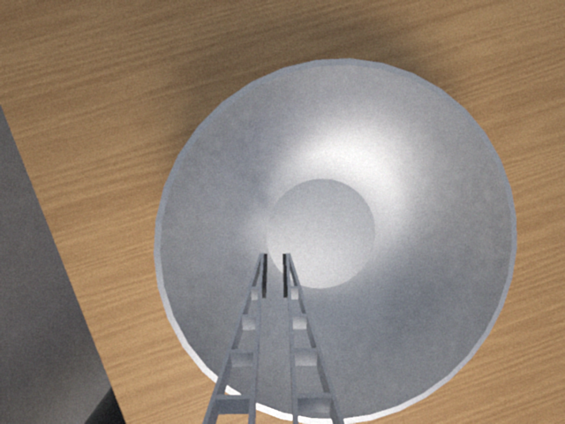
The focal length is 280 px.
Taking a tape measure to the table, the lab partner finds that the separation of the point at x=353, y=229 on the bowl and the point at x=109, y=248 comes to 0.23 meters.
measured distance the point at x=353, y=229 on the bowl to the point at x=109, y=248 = 0.23 meters.
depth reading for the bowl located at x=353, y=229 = 0.276 meters.
